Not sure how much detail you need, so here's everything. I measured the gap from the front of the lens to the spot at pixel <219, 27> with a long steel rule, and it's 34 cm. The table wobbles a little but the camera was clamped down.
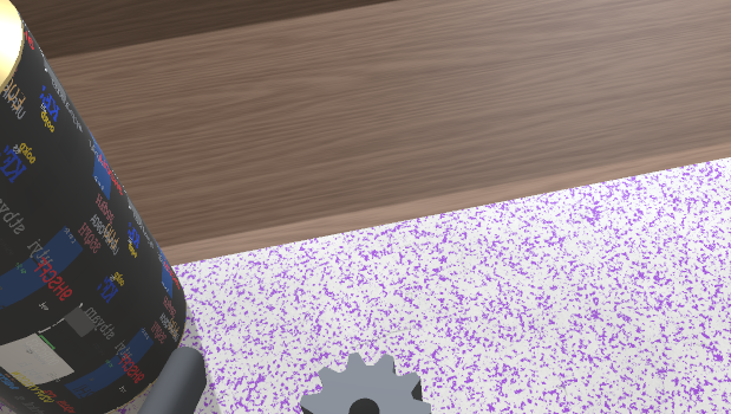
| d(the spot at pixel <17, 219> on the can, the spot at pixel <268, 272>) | 10.5 cm. |
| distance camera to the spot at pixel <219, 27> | 34 cm. |
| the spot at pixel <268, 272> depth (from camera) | 25 cm. |
